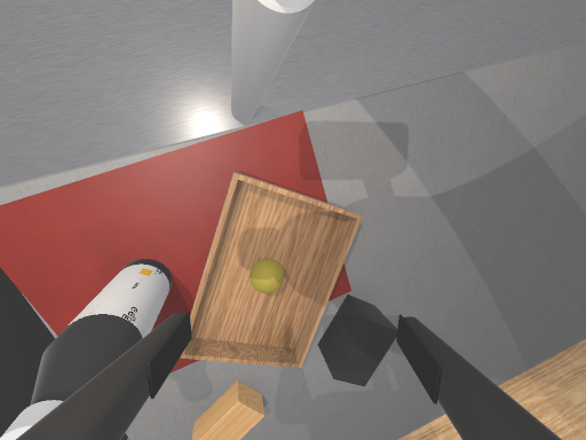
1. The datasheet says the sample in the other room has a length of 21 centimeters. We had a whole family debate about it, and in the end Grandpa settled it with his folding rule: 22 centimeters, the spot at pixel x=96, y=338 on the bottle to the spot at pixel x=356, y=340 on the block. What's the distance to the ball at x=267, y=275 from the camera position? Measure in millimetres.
215 mm.
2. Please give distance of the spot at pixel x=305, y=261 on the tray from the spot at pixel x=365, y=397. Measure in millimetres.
251 mm.
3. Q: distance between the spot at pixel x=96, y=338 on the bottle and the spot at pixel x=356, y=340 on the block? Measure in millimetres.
220 mm.
